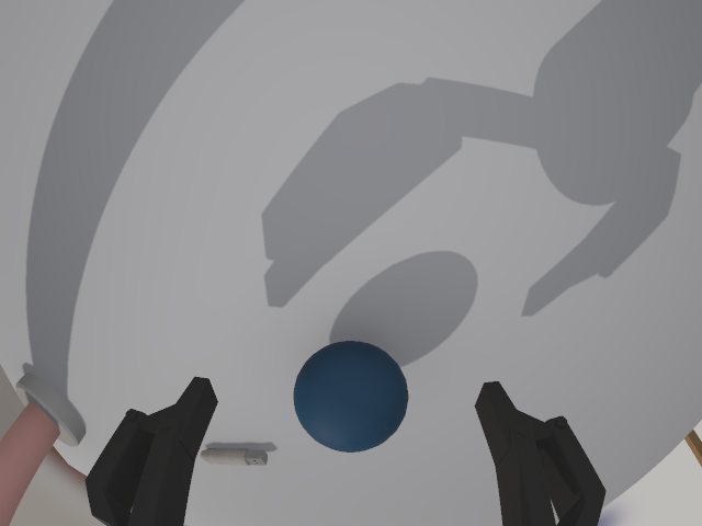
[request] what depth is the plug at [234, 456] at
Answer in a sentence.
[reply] I'd estimate 163 mm.
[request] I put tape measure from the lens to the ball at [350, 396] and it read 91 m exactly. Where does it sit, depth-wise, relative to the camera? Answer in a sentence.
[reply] About 91 mm, going by the photo. Is 91 m a typo?
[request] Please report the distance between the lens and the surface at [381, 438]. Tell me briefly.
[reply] 93 mm from the camera.
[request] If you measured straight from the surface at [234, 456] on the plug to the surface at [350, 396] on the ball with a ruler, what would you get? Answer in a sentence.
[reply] It's about 131 mm.
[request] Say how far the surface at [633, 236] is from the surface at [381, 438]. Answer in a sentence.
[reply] I get 135 mm.
